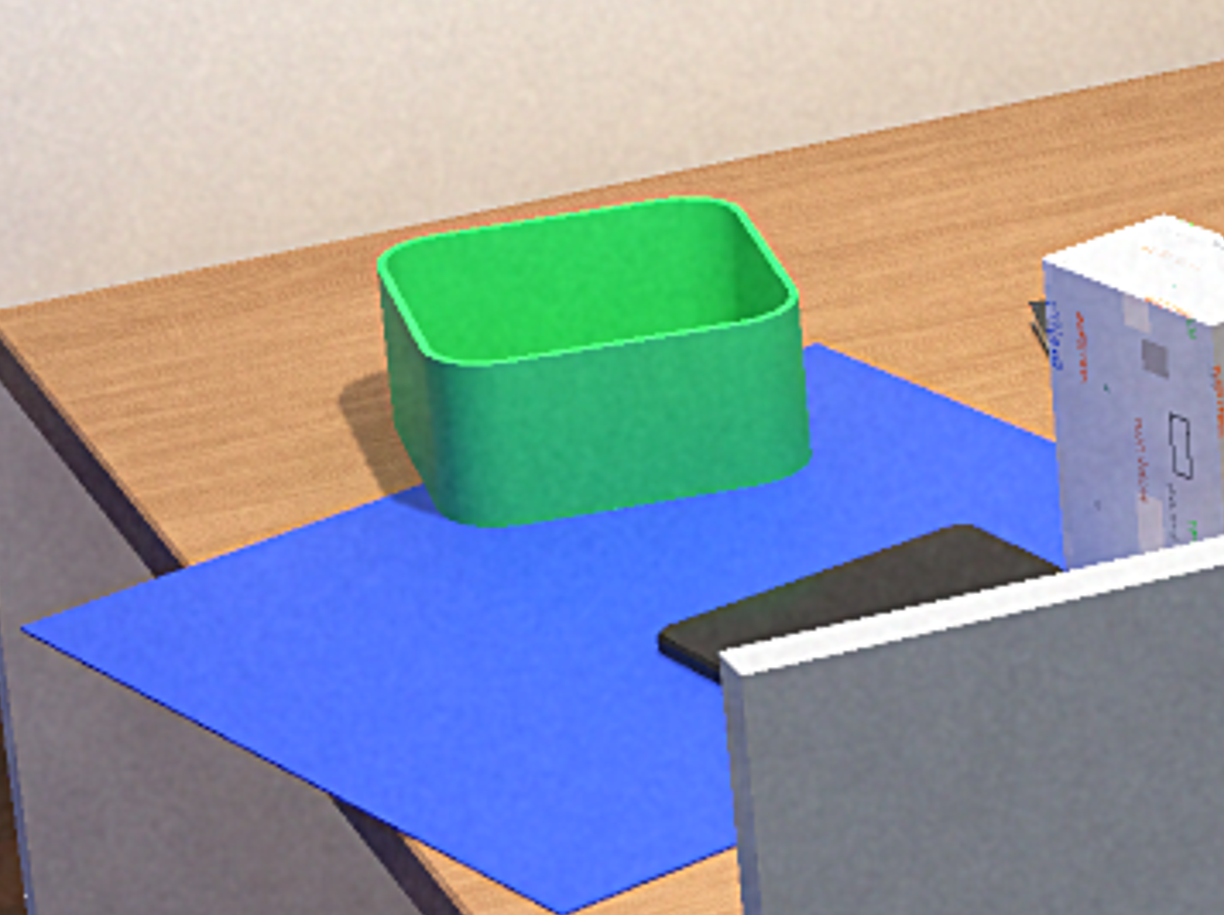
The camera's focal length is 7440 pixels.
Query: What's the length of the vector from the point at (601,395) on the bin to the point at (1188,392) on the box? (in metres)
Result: 0.35 m
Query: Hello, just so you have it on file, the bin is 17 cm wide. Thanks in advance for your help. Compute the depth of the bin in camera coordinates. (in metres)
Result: 3.02 m
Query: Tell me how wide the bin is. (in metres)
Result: 0.17 m
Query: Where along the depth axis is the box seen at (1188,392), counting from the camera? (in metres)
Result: 2.77 m
